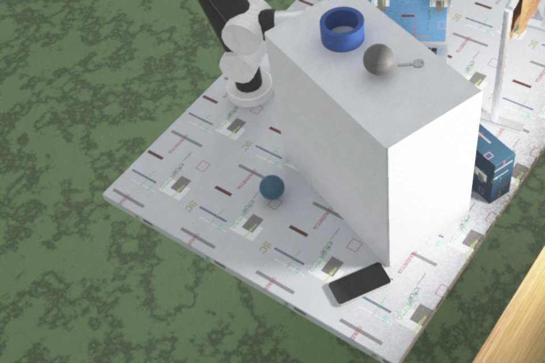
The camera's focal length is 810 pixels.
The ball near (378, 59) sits 1.7 metres from the camera.
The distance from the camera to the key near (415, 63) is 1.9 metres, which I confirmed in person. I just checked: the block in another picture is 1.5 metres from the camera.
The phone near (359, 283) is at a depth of 2.1 metres.
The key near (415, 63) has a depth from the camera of 1.9 metres.
